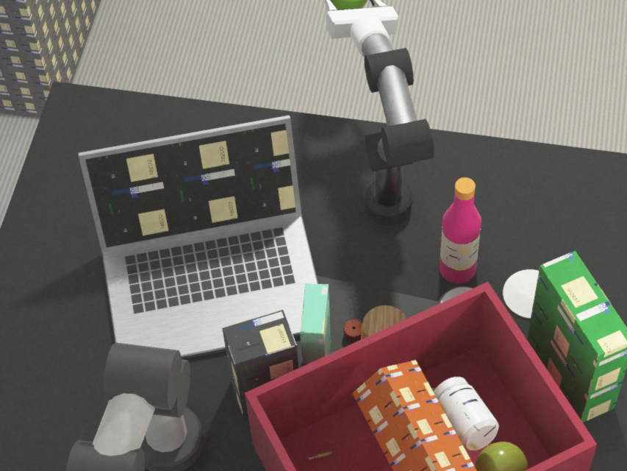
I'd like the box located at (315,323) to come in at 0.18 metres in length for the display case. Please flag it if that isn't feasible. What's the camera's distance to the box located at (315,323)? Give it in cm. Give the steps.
True span ~ 11.5 cm
Endpoints: (315, 284), (315, 360)
Span in the image = 360 - 284 = 76 px
Focal length ~ 1470 px
Depth = focal length * true span / span in the image = 1470 * 11.5 / 76 = 222.4 cm
